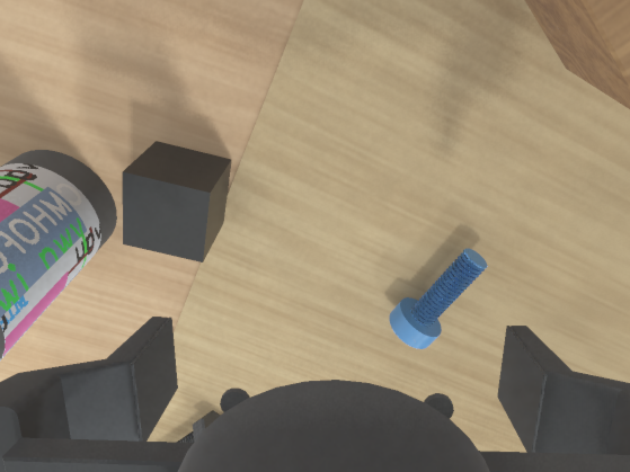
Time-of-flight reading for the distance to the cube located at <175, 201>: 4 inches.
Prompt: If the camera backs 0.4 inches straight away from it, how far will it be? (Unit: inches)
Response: 4.4 inches

